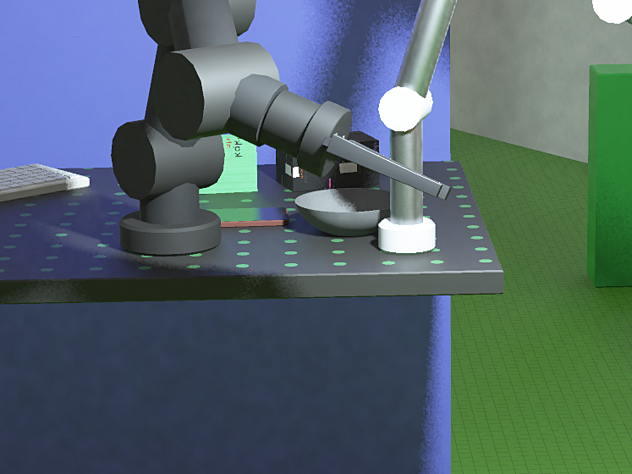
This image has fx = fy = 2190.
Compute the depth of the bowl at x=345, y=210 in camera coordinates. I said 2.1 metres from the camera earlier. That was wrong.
2.85 metres
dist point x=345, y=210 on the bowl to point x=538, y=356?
1.7 metres
